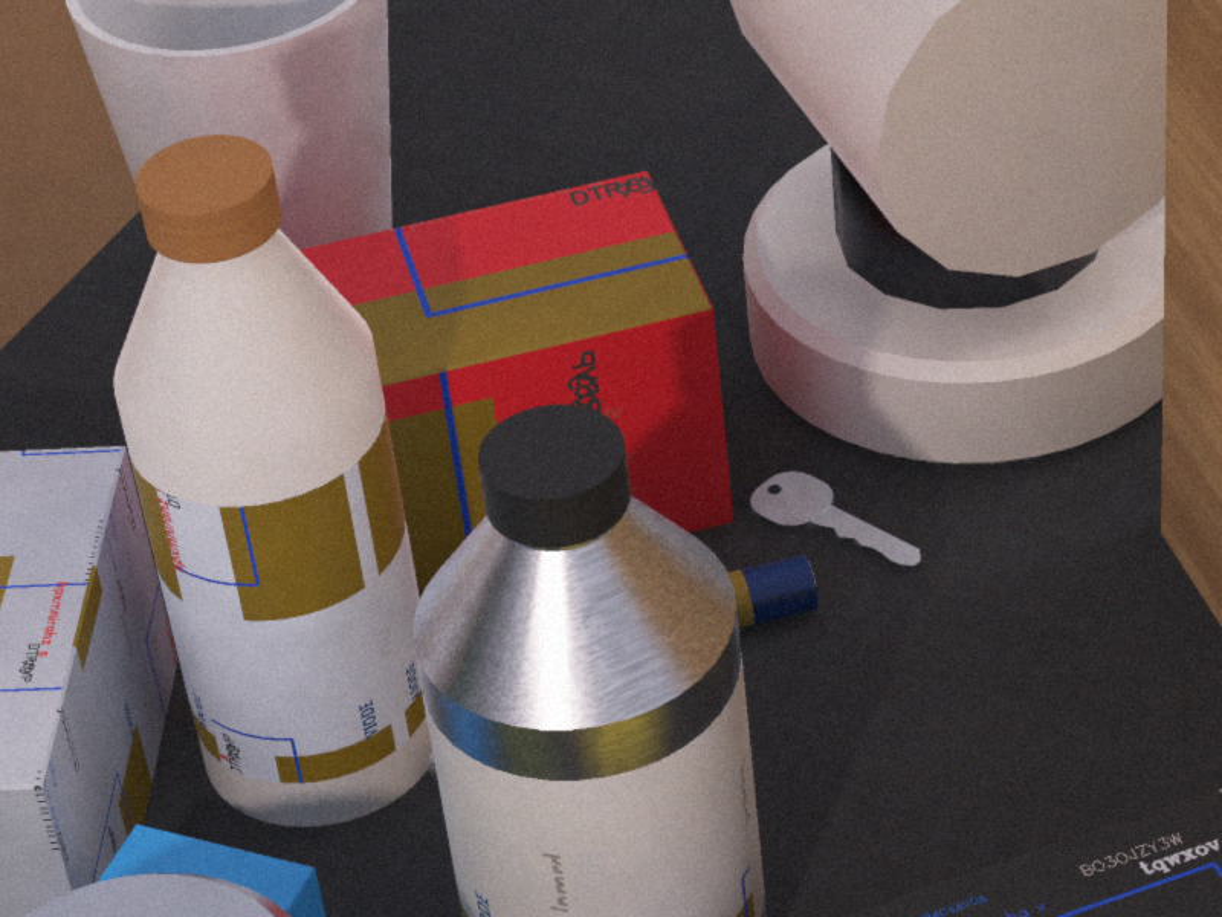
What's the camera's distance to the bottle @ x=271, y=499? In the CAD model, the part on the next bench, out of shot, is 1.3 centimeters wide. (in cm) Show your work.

Physical span ~ 5.8 cm
Edge pixels: (143, 504), (393, 454)
Span in the image = sqrt((393 - 143)**2 + (504 - 454)**2) = 255 px
Focal length ~ 3360 px
Depth = focal length * physical span / span in the image = 3360 * 5.8 / 255 = 76.4 cm
